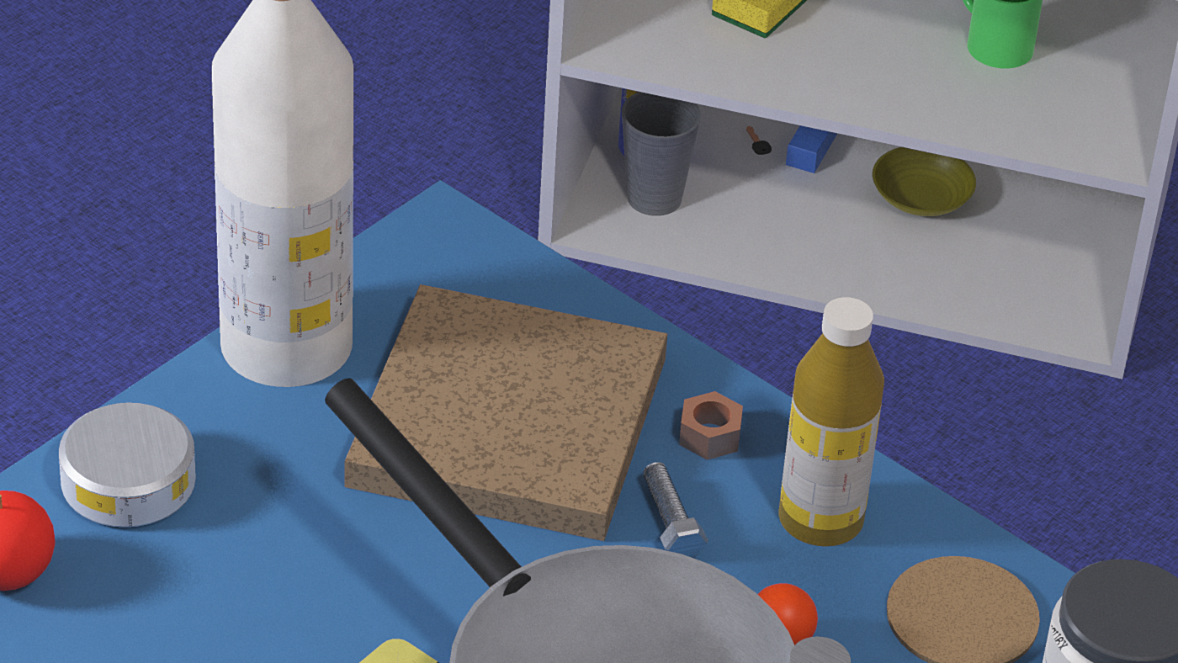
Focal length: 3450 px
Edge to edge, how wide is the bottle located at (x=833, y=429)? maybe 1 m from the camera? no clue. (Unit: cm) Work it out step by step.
Distance ≈ 213.1 cm
Edges: (790, 416), (878, 427)
Size in the image = √((878 − 790)² + (427 − 416)²) = 89 px
Actual size = distance × size in the image / focal length = 213.1 × 89 / 3450 = 5.5 cm
